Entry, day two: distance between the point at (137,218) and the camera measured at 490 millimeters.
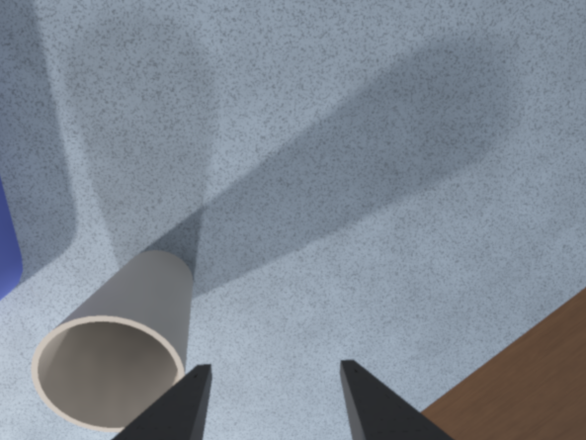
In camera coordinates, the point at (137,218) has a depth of 490 millimeters.
